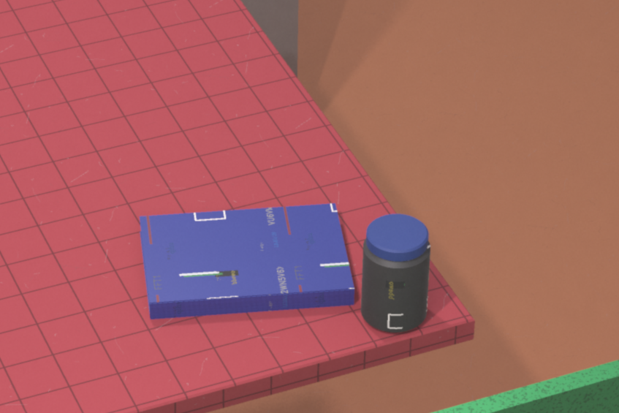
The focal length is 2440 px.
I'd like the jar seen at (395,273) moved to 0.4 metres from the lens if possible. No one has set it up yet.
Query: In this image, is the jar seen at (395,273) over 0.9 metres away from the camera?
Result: Yes.
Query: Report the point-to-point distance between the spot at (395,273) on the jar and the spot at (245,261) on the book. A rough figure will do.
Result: ~0.2 metres
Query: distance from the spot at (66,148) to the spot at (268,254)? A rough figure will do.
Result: 0.3 metres
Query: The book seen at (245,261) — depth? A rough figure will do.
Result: About 2.6 metres.
